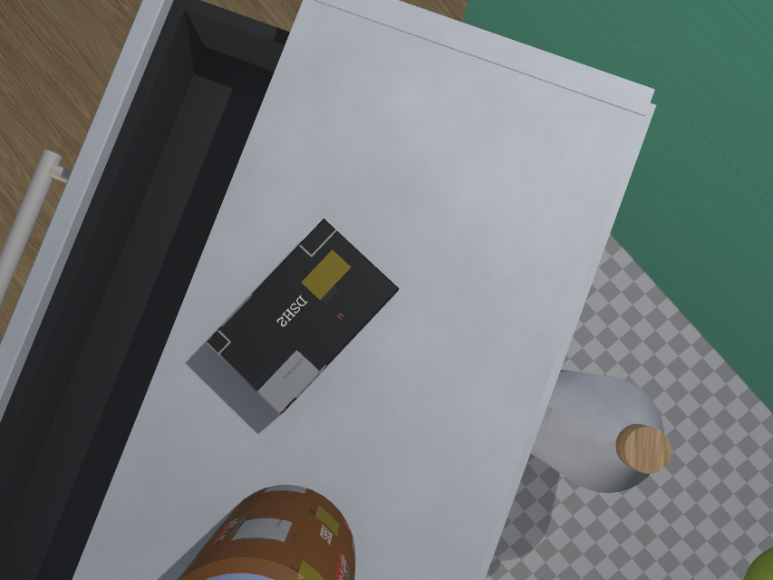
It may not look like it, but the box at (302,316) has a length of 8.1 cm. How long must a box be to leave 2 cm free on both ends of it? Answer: 12.1 cm
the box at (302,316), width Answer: 4.9 cm
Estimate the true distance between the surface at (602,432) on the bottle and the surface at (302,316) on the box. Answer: 26.4 cm
